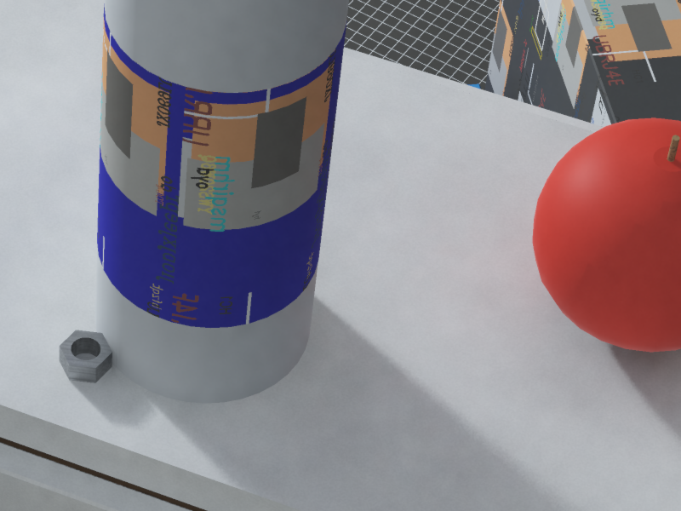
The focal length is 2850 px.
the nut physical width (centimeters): 1.8
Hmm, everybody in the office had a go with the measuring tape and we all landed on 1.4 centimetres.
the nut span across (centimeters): 1.4
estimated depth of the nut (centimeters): 76.1
